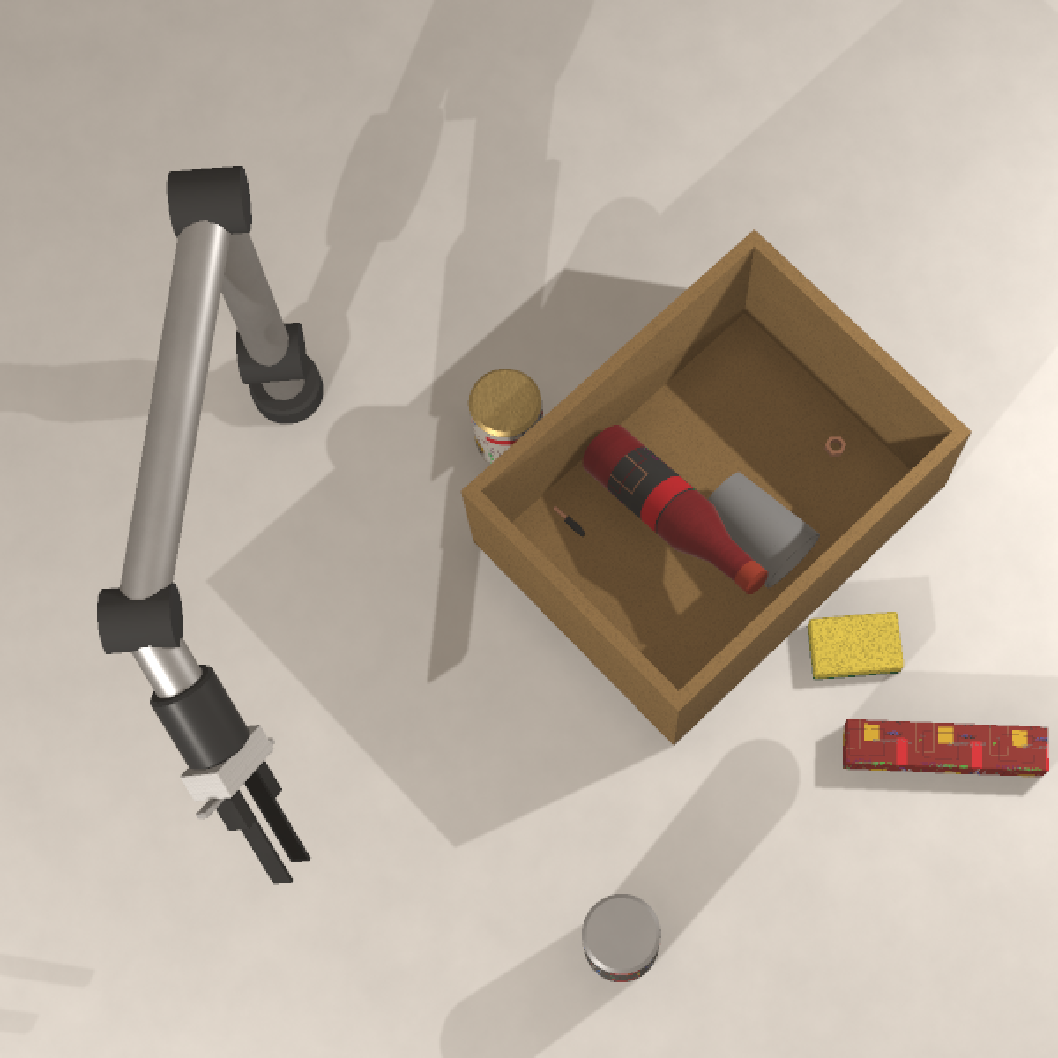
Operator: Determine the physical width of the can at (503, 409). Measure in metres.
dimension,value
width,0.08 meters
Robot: 0.08 meters.
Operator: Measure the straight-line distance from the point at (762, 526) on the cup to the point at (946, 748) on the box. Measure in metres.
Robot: About 0.29 meters.
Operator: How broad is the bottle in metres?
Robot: About 0.06 meters.
